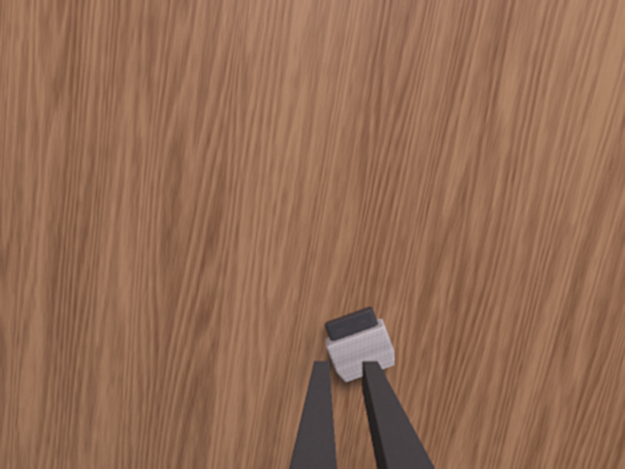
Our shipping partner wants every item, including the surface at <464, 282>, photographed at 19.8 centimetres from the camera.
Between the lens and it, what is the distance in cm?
23 centimetres.
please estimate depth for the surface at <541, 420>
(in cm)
24.3 centimetres.
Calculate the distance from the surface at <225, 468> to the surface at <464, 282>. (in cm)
15.1 centimetres.
